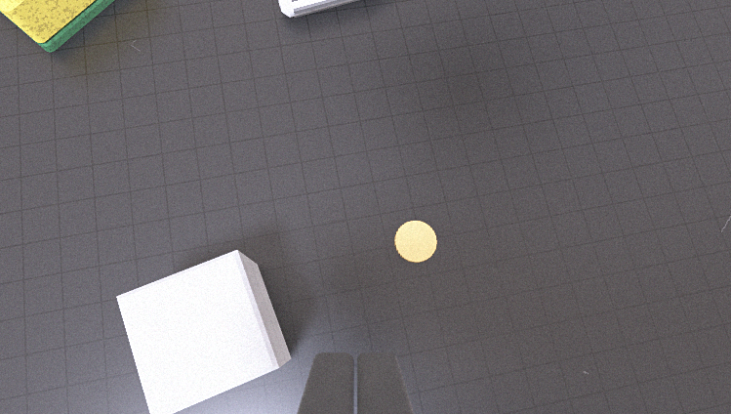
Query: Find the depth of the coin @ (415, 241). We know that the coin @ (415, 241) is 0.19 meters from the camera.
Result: 0.19 meters.
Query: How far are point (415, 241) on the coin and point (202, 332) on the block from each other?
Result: 0.092 meters
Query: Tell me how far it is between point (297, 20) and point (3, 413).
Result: 0.204 meters
